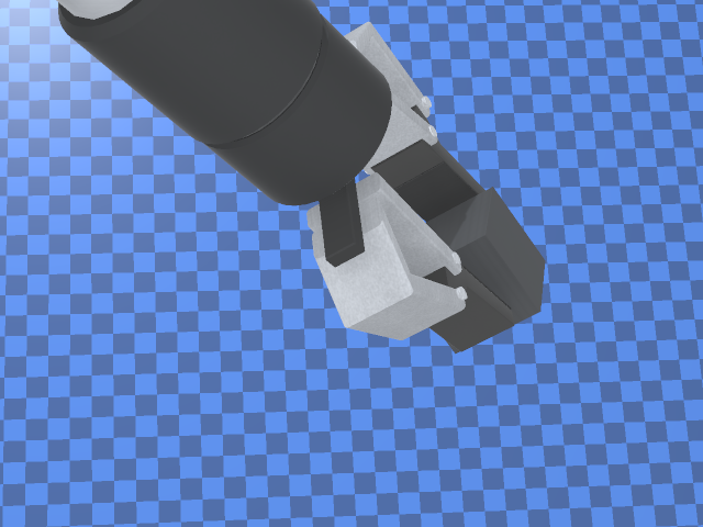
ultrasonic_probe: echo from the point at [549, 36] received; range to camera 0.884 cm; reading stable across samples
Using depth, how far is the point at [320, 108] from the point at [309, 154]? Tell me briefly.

Roughly 0.016 m.

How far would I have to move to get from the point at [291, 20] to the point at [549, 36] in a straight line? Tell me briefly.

About 0.393 m apart.

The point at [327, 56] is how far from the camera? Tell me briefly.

0.526 m.

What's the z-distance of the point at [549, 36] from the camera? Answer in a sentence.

That 0.884 cm doesn't fit this picture. I'd estimate 0.884 m.

